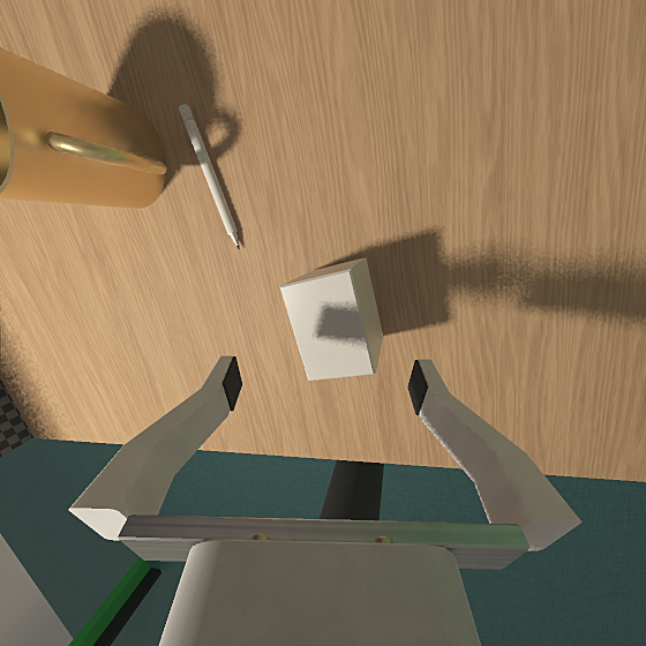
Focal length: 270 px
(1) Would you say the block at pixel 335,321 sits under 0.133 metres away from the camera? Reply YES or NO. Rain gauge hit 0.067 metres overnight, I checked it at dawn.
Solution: NO
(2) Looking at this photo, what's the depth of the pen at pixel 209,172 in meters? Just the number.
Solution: 0.223
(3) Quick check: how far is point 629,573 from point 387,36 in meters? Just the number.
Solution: 2.014
